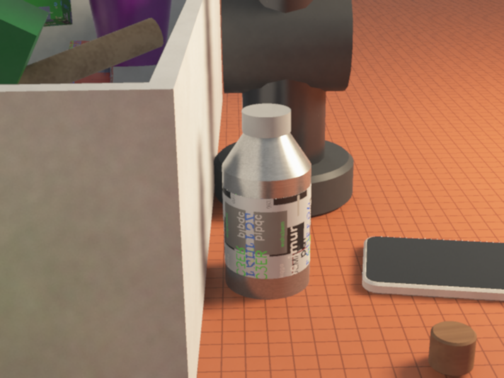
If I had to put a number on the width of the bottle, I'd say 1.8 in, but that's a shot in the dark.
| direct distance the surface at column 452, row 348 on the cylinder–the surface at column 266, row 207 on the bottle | 5.3 in |
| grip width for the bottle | 2.1 in |
